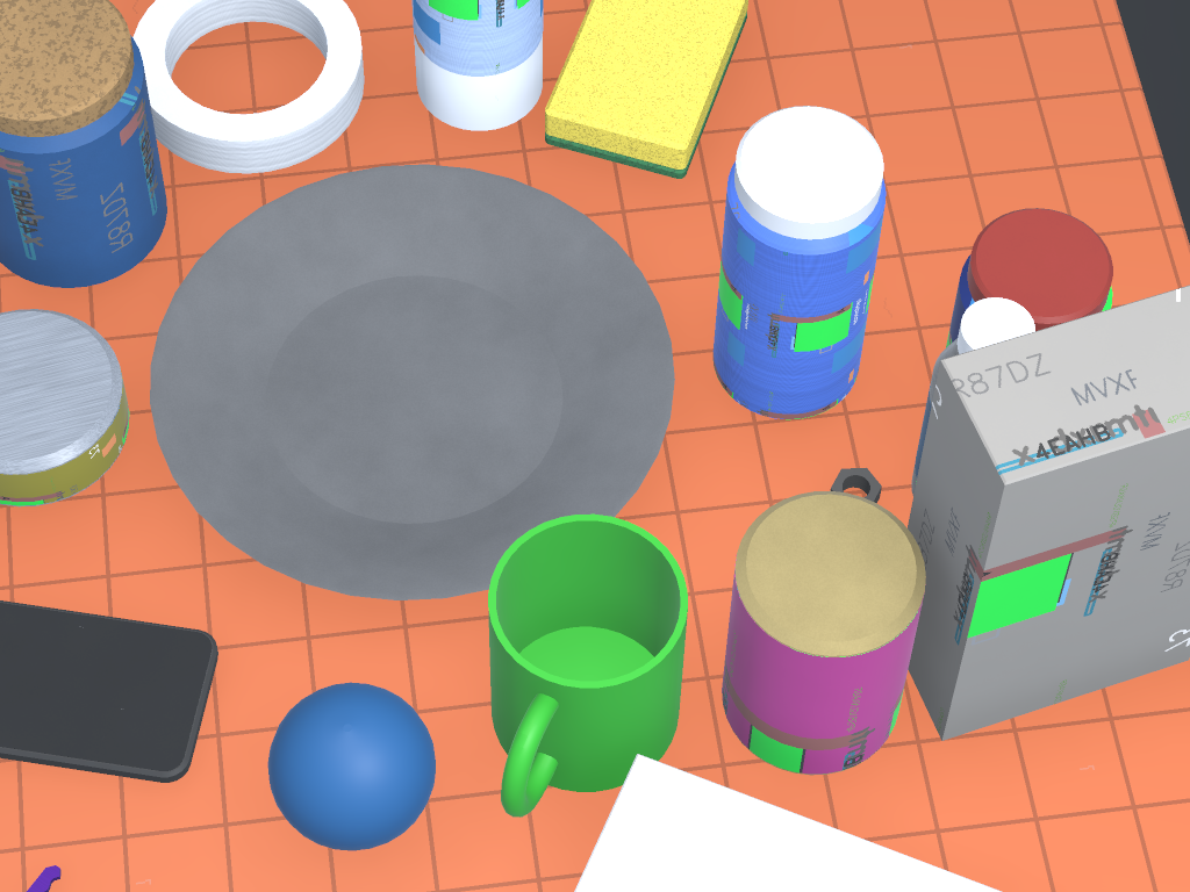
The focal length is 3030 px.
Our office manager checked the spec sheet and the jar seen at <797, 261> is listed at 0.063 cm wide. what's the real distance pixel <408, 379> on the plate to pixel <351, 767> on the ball 0.228 m
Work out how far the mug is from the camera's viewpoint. 1.276 m
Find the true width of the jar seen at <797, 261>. 0.063 cm can't be right. It looks like about 0.063 m.
